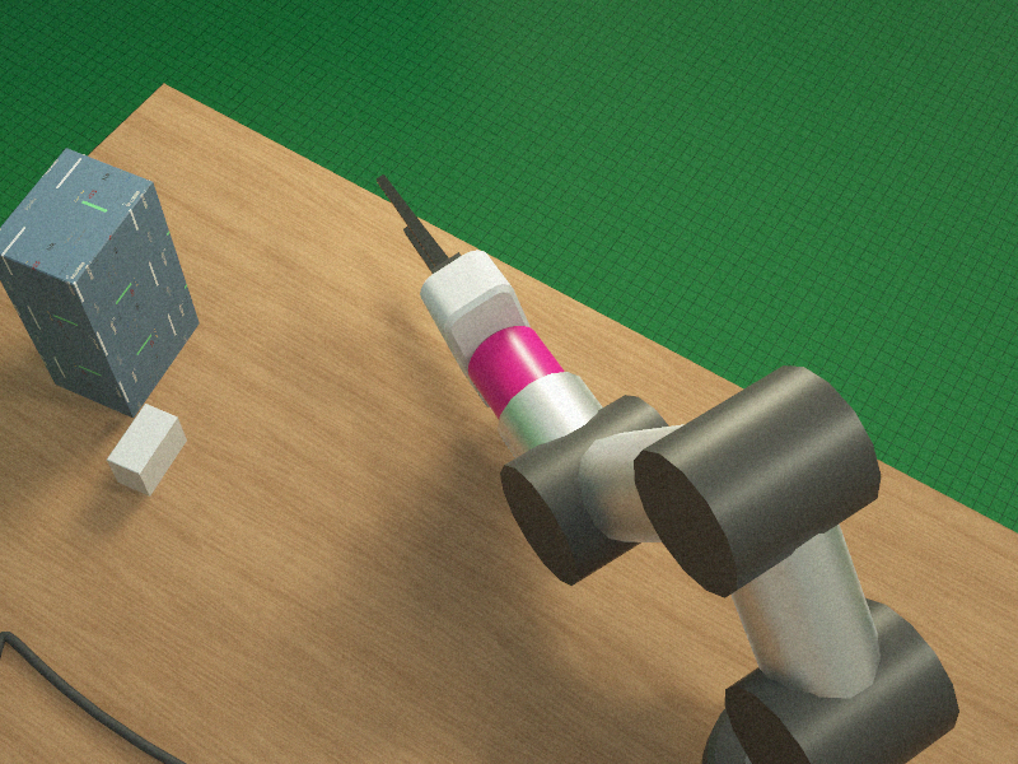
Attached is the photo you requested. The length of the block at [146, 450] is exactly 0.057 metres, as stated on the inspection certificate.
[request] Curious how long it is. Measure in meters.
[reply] 0.057 metres
